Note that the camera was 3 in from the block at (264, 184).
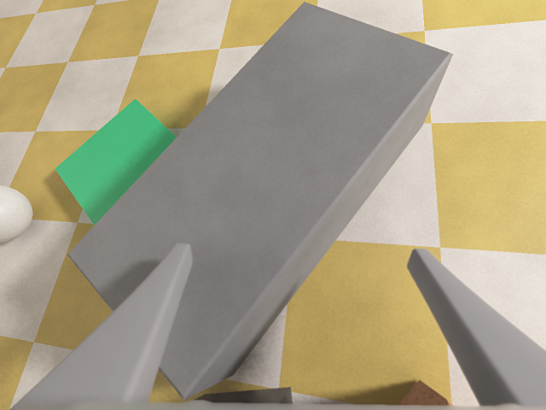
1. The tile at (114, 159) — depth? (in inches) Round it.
5 in
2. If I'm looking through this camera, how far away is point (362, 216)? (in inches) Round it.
4 in
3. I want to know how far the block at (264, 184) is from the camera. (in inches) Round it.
3 in
